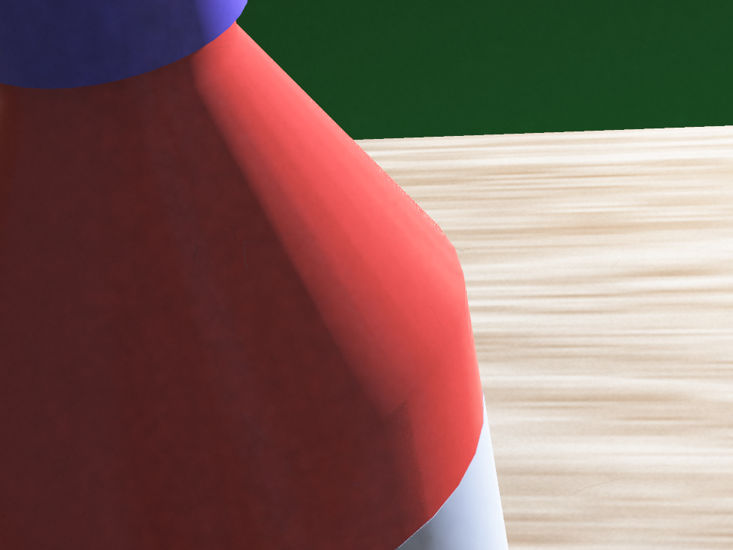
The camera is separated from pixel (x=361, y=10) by 3.108 metres.
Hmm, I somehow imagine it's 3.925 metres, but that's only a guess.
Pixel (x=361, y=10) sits 3.108 metres from the camera.
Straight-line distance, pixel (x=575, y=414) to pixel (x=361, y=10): 2.742 metres.
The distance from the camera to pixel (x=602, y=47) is 2.895 metres.
